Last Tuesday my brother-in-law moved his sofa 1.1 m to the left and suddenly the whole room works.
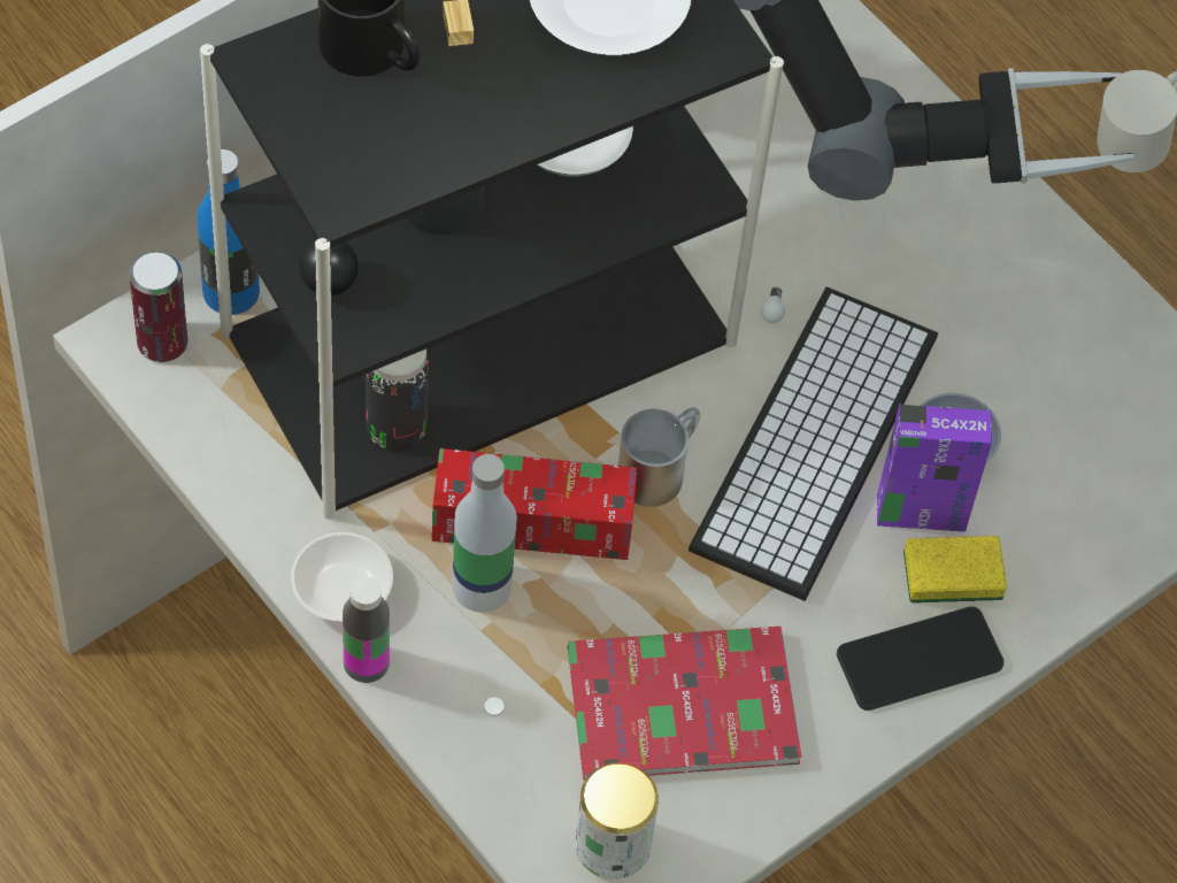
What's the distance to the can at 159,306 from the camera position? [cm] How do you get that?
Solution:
Real span ≈ 5.1 cm
Edges: (133, 309), (184, 304)
Span in pixels = √((184 − 133)² + (309 − 304)²) = 51 px
Focal length ≈ 3360 px
Depth = focal length × real span ÷ span in pixels = 3360 × 5.1 ÷ 51 = 336.0 cm
